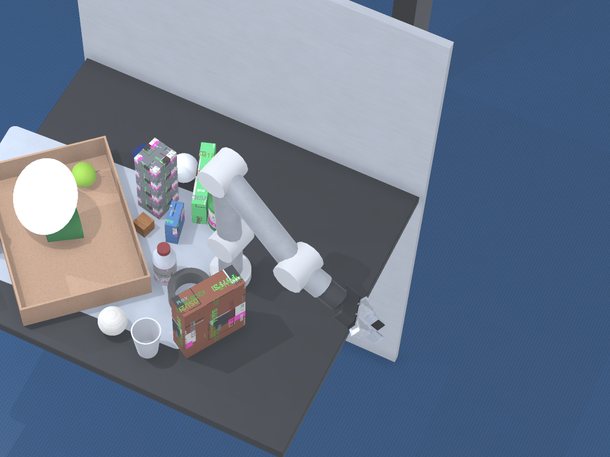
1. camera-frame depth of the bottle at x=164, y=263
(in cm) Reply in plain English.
Measured from the camera, the bottle at x=164, y=263 is 394 centimeters away.
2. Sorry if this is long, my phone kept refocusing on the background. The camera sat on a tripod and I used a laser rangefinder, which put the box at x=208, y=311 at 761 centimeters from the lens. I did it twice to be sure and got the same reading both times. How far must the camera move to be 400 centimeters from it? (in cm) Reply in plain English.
It works out to 361 centimeters.
